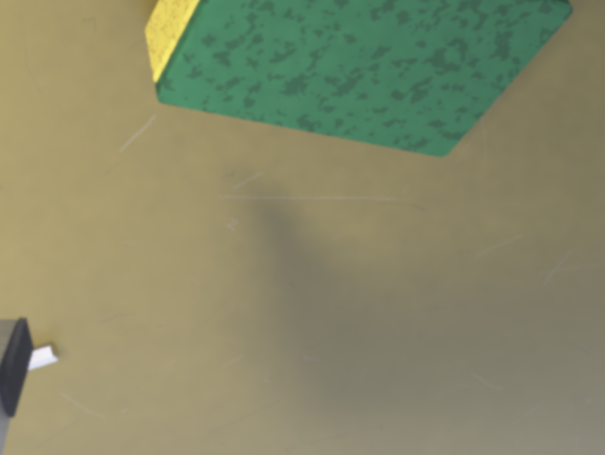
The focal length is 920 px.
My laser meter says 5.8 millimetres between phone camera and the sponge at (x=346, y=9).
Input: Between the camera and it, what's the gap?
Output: That 5.8 millimetres doesn't fit this picture. I'd estimate 227 millimetres.
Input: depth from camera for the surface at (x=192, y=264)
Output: 355 millimetres
